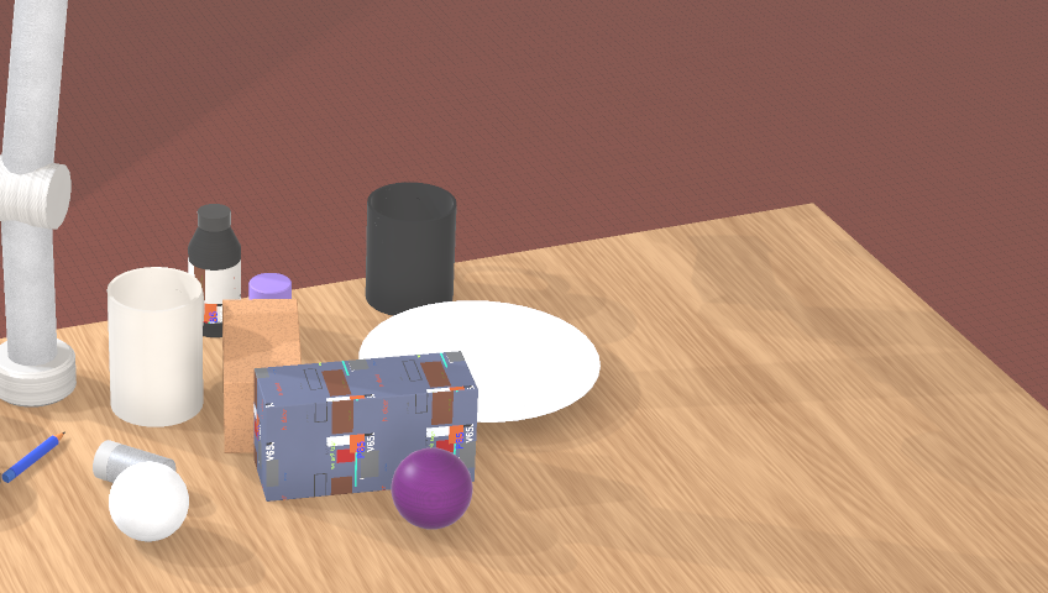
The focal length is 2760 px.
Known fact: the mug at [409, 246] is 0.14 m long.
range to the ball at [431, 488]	2.51 m
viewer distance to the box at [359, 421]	2.57 m
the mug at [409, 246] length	0.14 m
